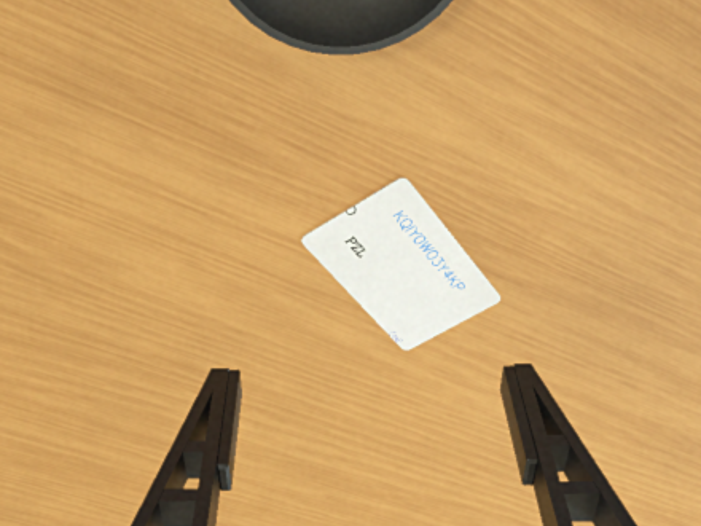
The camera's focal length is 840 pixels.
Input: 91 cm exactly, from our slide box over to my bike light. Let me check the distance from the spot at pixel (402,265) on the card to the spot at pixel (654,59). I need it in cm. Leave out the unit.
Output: 13.4
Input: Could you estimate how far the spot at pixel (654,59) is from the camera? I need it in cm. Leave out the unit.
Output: 31.8
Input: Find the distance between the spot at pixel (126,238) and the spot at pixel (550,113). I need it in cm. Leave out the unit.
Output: 18.2
